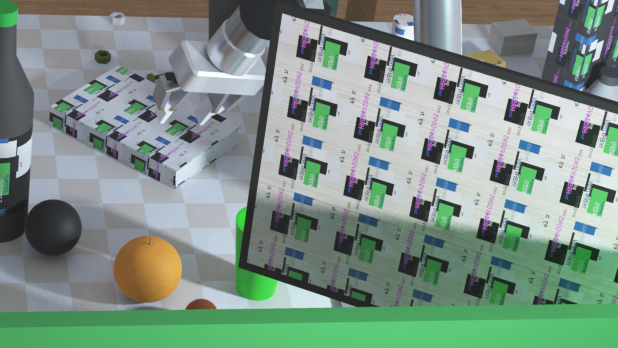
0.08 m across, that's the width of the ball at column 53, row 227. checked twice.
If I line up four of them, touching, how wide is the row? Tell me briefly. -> That comes to 0.32 m.
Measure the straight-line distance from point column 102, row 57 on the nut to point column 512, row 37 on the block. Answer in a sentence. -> The Euclidean distance from point column 102, row 57 on the nut to point column 512, row 37 on the block measures 0.74 m.
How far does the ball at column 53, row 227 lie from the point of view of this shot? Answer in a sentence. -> The ball at column 53, row 227 sits 2.58 m from the camera.
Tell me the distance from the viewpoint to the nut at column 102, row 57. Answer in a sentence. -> The distance from the camera to the nut at column 102, row 57 is 3.07 m.
